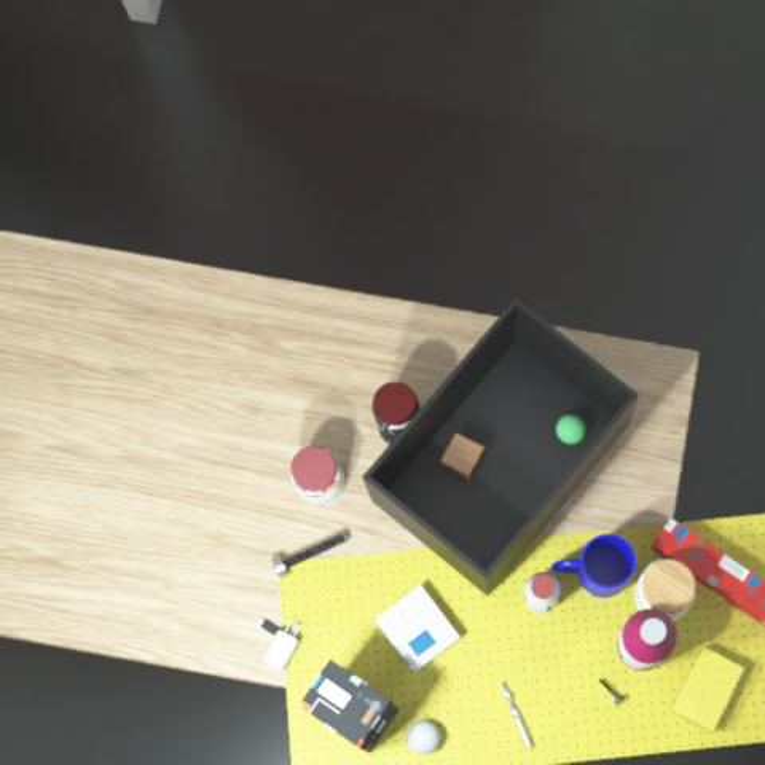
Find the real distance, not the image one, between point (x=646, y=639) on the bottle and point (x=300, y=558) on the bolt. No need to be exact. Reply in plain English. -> My estimate is 0.5 m.
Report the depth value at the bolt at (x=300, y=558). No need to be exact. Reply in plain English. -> It's about 2.2 m away.
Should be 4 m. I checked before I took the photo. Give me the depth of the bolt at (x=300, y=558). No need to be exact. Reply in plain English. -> The depth is 4 m.
